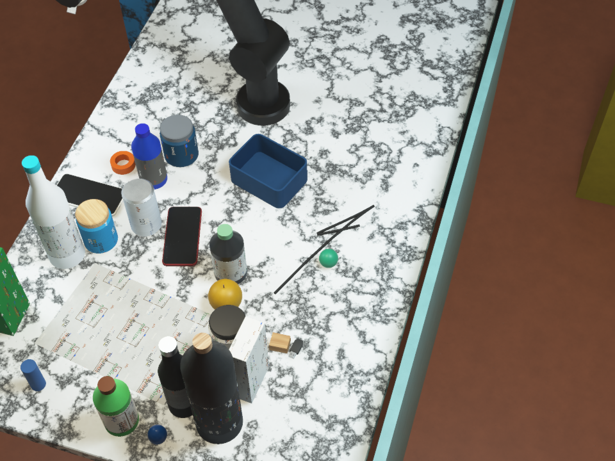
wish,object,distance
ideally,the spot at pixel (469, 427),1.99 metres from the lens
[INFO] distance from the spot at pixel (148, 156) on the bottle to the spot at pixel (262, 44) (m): 0.34
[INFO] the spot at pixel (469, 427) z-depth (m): 2.67
